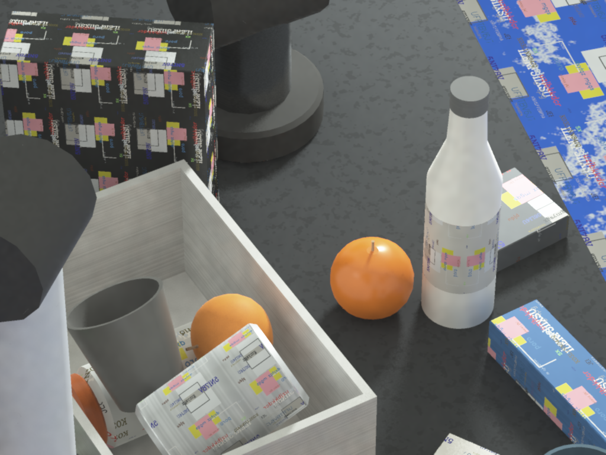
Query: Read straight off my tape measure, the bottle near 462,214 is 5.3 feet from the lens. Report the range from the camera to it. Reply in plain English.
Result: You said it's 5.3 feet.
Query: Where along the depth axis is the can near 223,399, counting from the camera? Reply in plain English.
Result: The depth is 4.9 feet.
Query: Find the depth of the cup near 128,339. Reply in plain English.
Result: The camera is 5 feet from the cup near 128,339.
